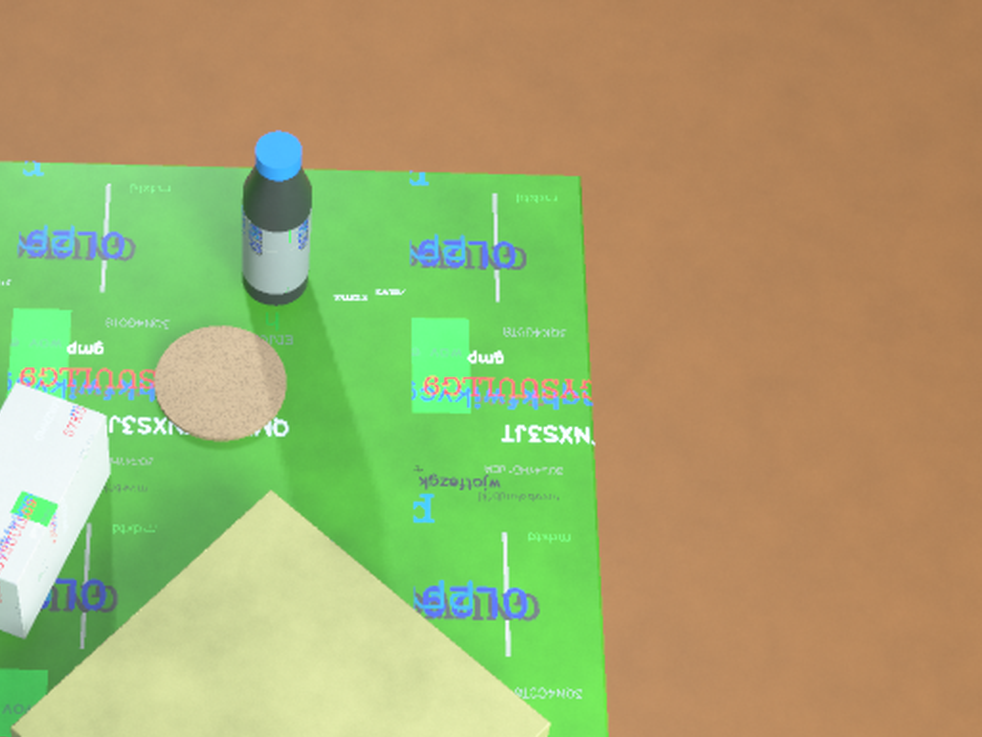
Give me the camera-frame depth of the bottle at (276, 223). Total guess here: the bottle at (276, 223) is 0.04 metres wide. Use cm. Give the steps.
True size ≈ 4.4 cm
Edges: (244, 218), (311, 220)
Size in pixels = √((311 - 244)² + (220 - 218)²) = 67 px
Focal length ≈ 2720 px
Depth = focal length · true size / size in pixels = 2720 · 4.4 / 67 = 178.6 cm
